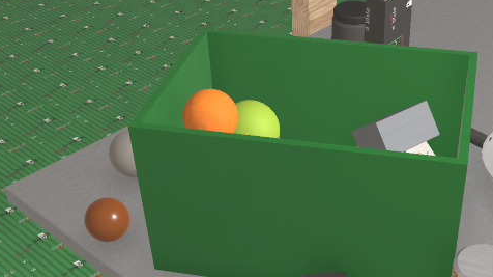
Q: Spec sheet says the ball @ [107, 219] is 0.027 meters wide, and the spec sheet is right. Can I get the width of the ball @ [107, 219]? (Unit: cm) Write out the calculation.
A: Real span = 2.7 cm (given)
So the width is 2.7 cm.
